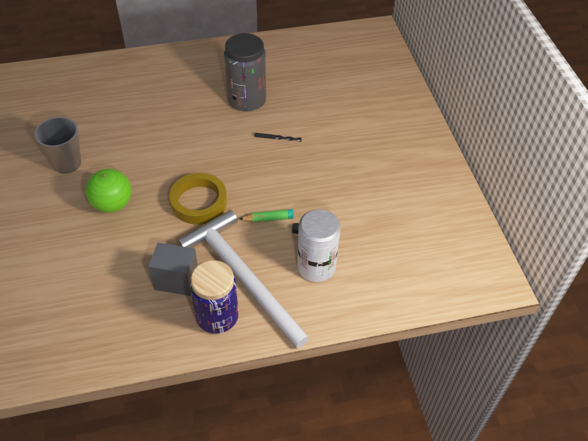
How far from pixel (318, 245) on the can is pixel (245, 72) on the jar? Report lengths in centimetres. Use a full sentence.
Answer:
Measured point to point, pixel (245, 72) on the jar and pixel (318, 245) on the can are 43.2 cm apart.
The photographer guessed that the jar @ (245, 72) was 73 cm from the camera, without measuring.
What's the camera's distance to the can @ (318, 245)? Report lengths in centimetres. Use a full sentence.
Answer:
The can @ (318, 245) has a depth from the camera of 109.7 cm.
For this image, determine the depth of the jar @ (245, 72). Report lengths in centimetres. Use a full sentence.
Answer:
The distance between the lens and the jar @ (245, 72) is 135 cm.
